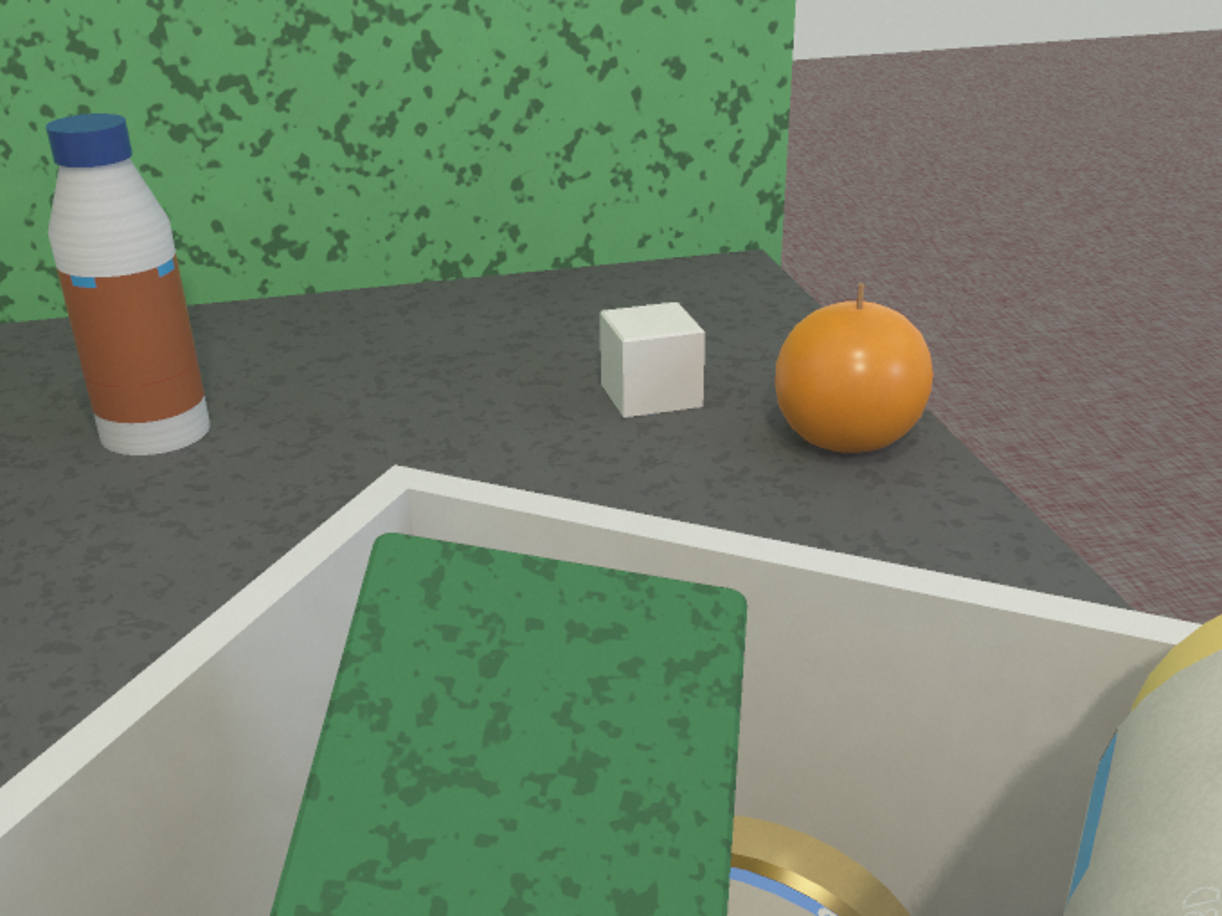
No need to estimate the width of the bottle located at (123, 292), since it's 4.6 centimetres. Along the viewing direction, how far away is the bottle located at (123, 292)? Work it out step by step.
True span = 4.6 cm (as stated)
Edge pixels: (64, 295), (179, 272)
Span in the image = √((179 - 64)² + (295 - 272)²) = 117 px
Focal length ≈ 1350 px
Distance = focal length × true span / span in the image = 1350 × 4.6 / 117 = 53.1 cm
